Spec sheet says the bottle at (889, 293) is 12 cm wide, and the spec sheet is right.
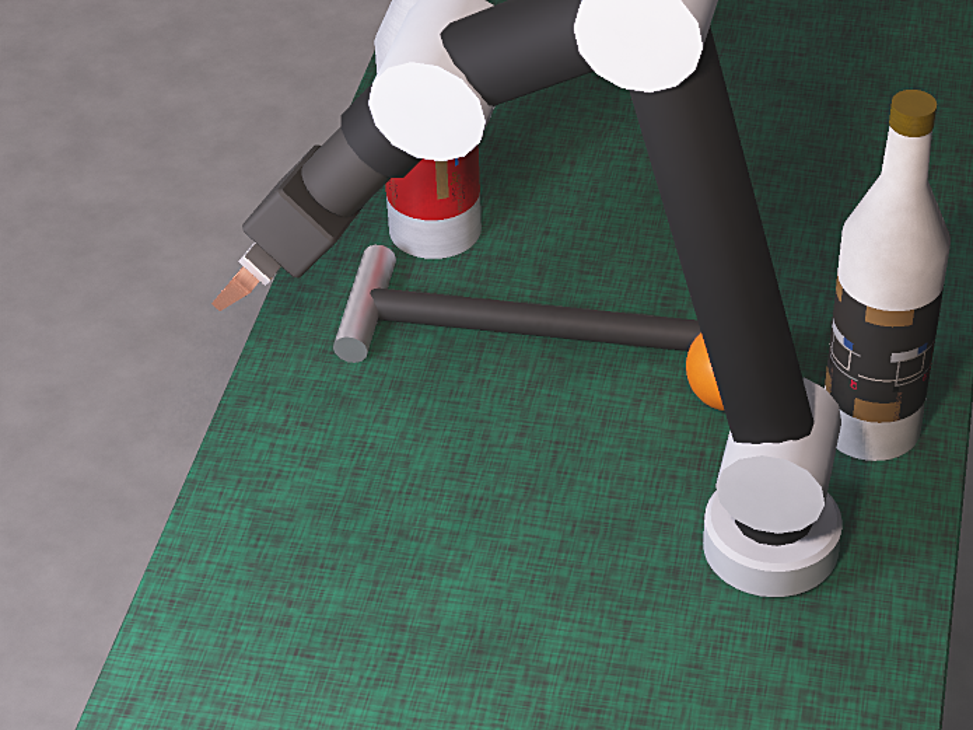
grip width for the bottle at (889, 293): 12 cm
